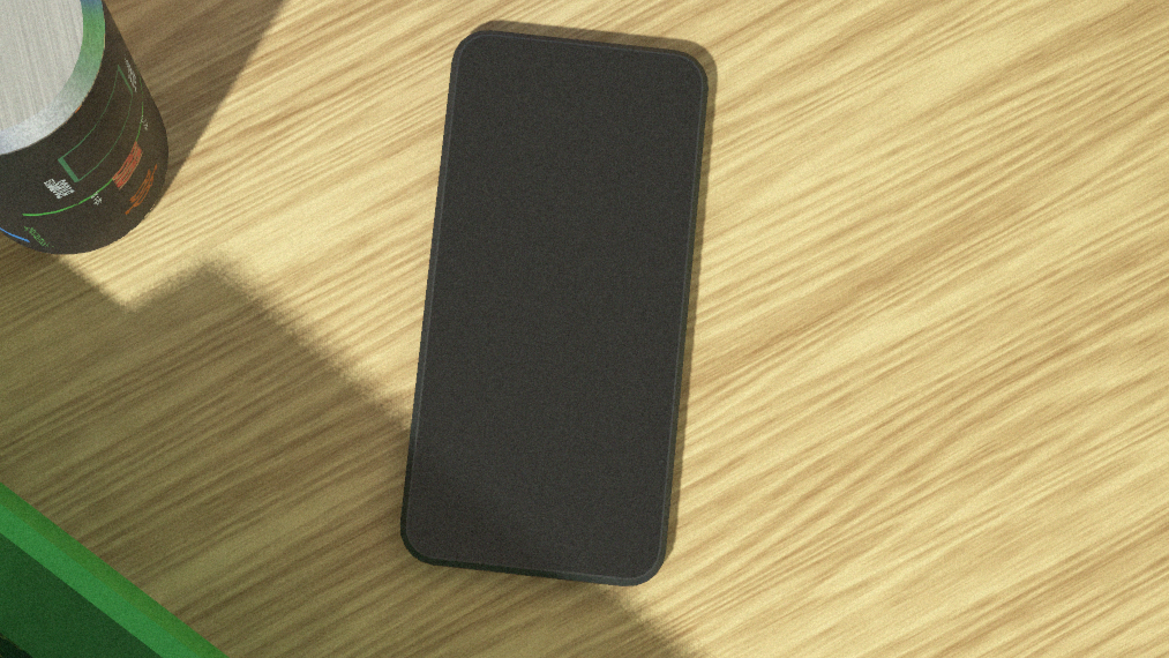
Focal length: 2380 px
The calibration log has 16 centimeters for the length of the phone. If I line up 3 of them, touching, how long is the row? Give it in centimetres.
It works out to 48 centimeters.
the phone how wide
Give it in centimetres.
7.7 centimeters
